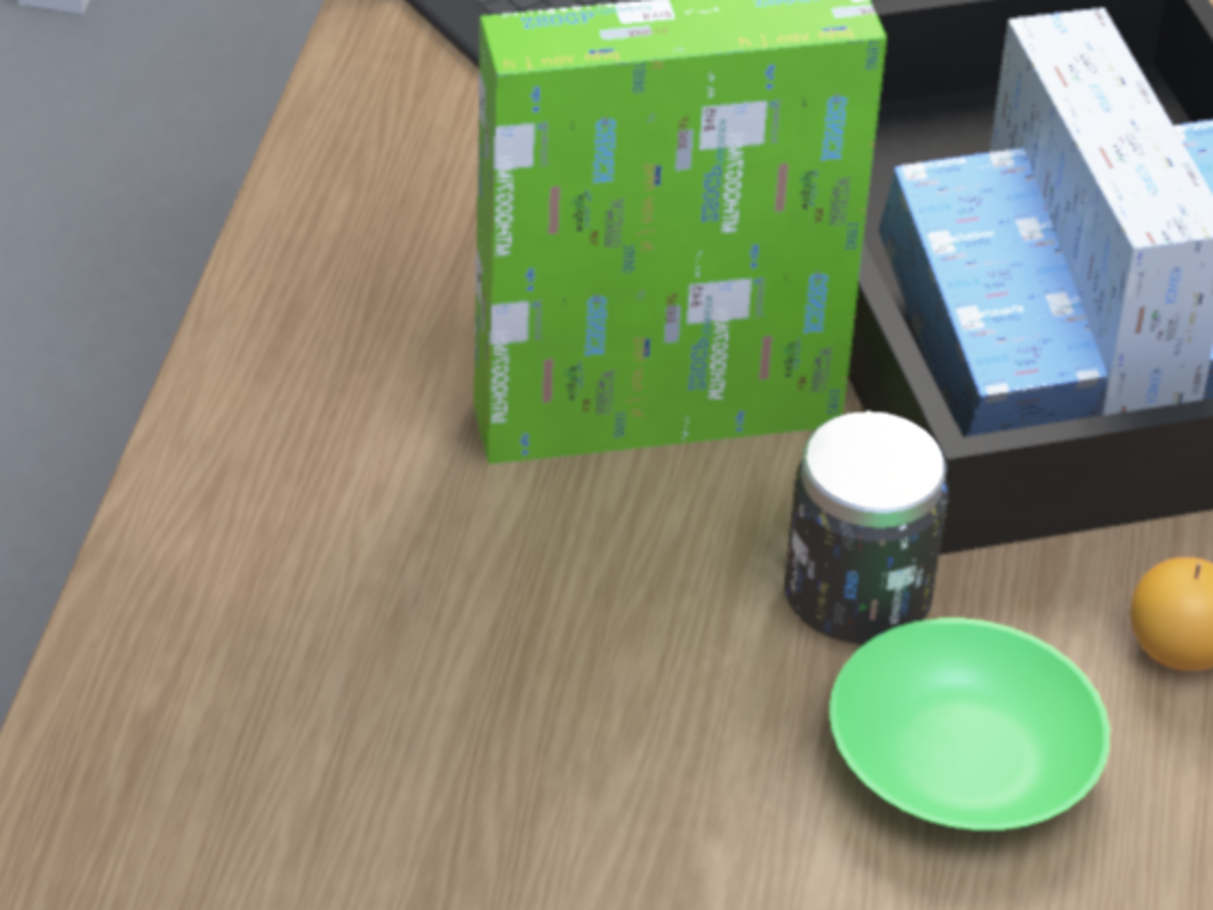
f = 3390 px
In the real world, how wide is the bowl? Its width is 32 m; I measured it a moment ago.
I think there's been a mix-up: it looks like 0.14 m, not 32 m.
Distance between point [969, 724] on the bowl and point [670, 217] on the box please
0.31 m
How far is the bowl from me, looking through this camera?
1.77 m
